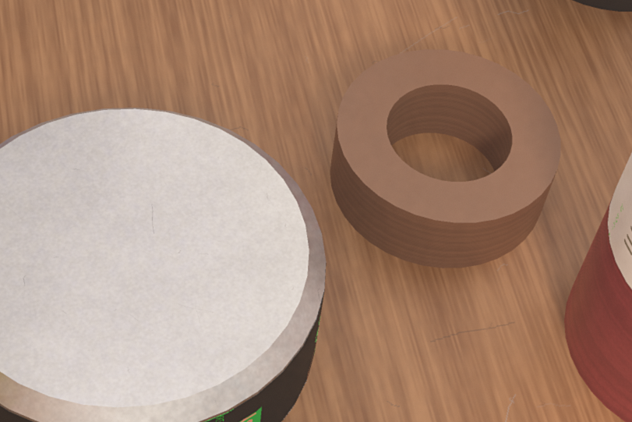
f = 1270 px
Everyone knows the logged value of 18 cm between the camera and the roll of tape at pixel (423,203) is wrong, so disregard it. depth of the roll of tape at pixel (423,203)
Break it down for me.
Actual size: about 5.5 cm
Edge pixels: (333, 143), (555, 174)
Size in the image = sqrt((555 - 333)^2 + (174 - 143)^2) = 224 px
Distance from the camera = focal length * actual size / size in the image = 1270 * 5.5 / 224 = 31.2 cm
